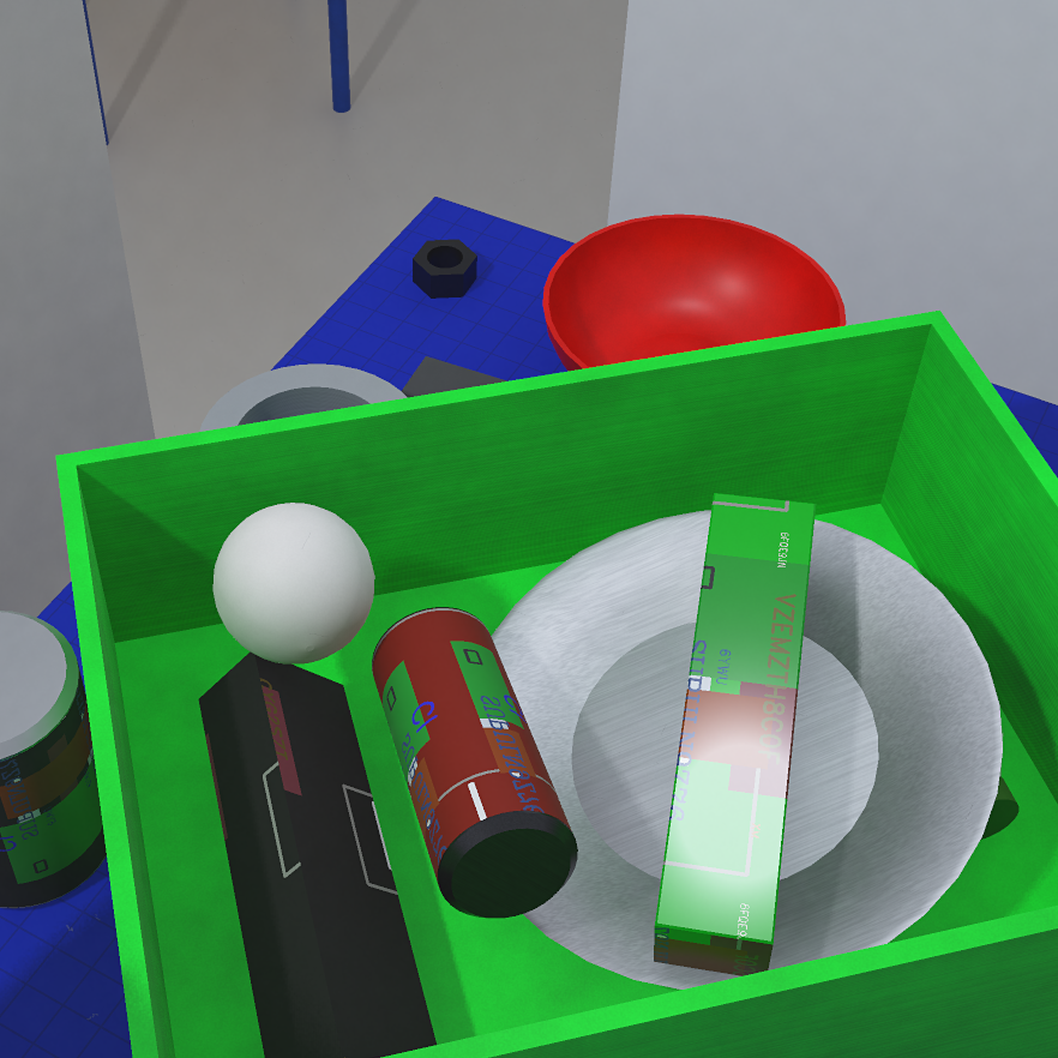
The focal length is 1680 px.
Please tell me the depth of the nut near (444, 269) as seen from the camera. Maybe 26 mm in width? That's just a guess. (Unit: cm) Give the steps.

Physical size ≈ 3.6 cm
Edge pixels: (413, 268), (476, 268)
Size in the image = 476 - 413 = 63 px
Distance = focal length × physical size / size in the image = 1680 × 3.6 / 63 = 96.0 cm
